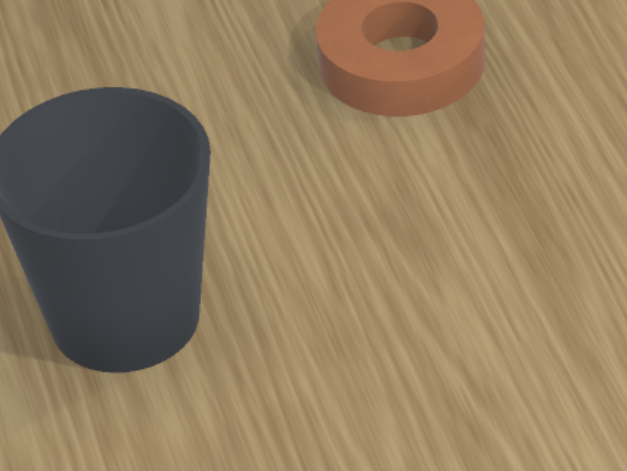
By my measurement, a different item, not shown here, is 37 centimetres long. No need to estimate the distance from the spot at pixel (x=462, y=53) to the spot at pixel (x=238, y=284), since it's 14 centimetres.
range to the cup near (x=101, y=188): 103 centimetres
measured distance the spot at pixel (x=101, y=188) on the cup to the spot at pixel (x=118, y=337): 6 centimetres
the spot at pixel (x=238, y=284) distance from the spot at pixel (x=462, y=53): 14 centimetres
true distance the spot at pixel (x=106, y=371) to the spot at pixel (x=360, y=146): 15 centimetres
